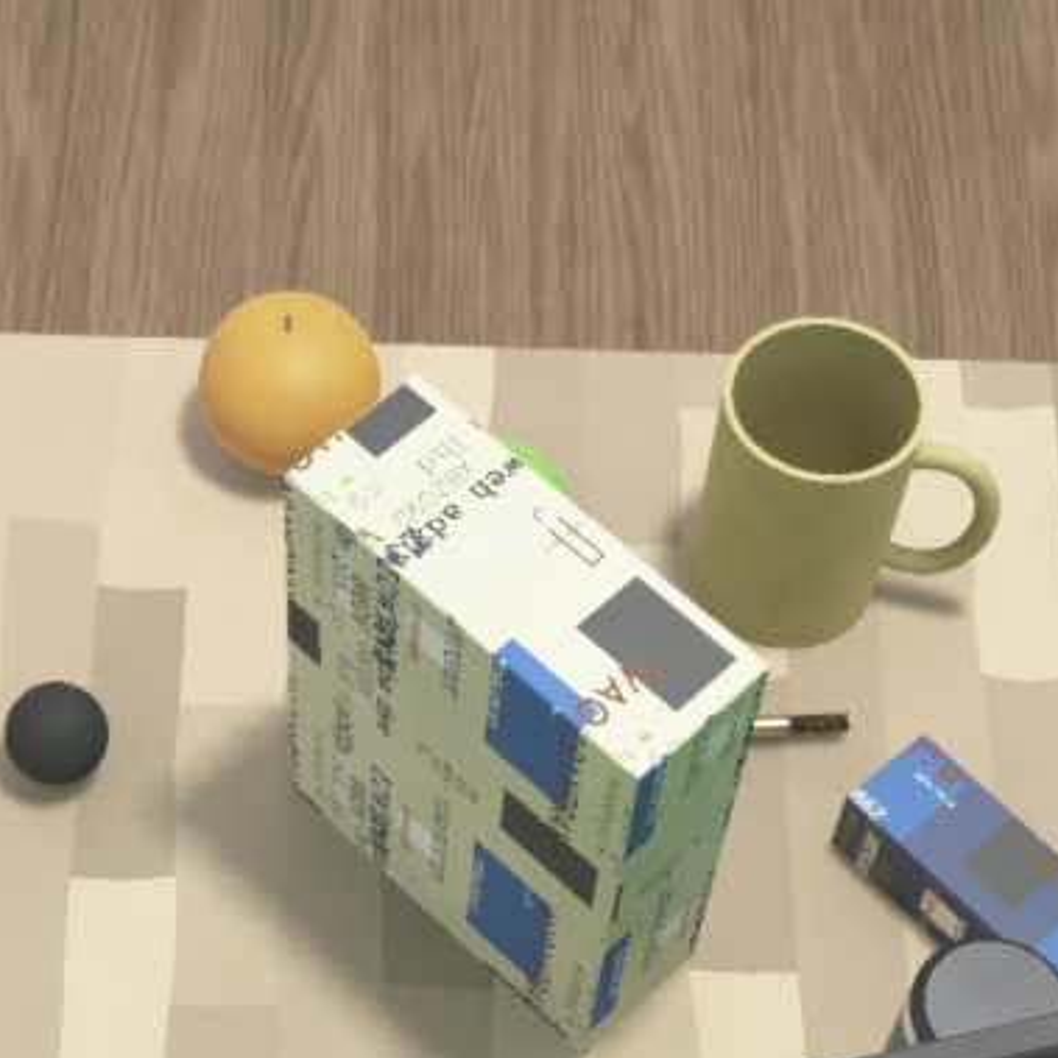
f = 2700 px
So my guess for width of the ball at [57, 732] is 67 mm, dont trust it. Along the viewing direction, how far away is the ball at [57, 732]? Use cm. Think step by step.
Actual size ≈ 3.7 cm
Endpoints: (19, 697), (90, 768)
Apparent size = √((90 - 19)² + (768 - 697)²) = 100 px
Depth = focal length × actual size / apparent size = 2700 × 3.7 / 100 = 99.9 cm
